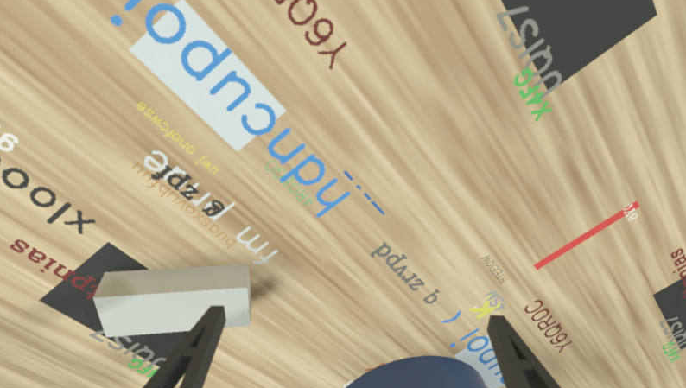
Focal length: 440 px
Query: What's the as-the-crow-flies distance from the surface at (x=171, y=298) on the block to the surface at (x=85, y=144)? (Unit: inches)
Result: Looks like 2.5 inches.
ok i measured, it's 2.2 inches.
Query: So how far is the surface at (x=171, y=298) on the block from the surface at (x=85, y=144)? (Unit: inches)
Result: Using the given value, 2.2 inches.
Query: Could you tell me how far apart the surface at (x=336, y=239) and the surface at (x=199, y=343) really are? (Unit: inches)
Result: 3 inches
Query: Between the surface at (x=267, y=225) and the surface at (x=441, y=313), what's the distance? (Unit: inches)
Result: It comes to 3.4 inches.
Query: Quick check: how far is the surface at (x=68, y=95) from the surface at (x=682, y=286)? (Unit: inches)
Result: It comes to 10.1 inches.
